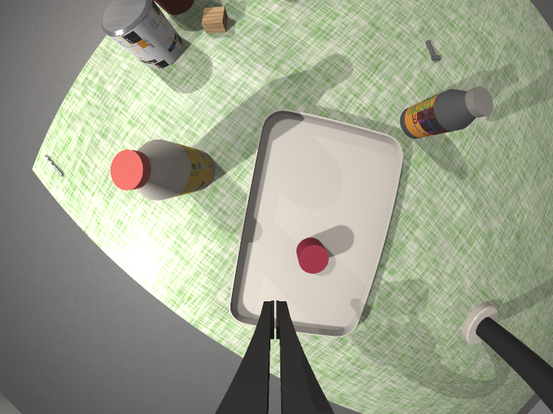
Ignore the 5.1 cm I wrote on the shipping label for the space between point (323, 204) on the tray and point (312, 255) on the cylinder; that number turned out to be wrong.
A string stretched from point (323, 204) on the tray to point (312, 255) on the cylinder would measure 7.2 cm.
